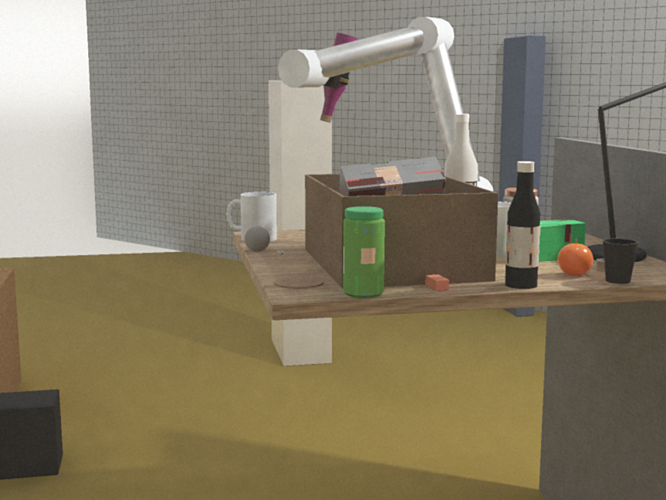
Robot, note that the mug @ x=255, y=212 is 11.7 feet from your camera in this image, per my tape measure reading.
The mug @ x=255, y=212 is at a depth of 11.7 feet.
